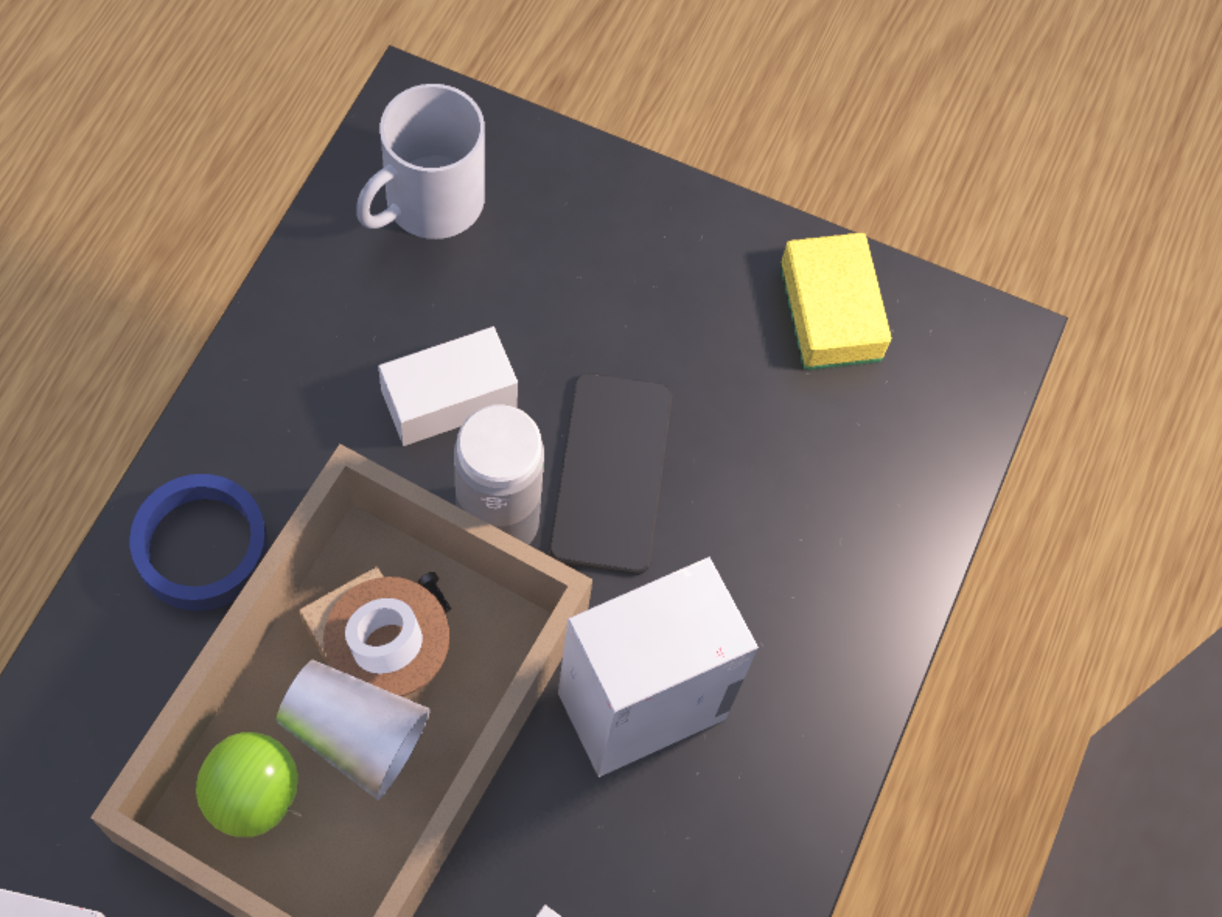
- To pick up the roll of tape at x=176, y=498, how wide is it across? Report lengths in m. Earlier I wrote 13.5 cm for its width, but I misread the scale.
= 0.097
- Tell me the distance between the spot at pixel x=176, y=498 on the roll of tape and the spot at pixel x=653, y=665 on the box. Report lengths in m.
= 0.397
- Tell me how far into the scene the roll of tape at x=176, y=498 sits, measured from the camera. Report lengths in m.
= 1.3
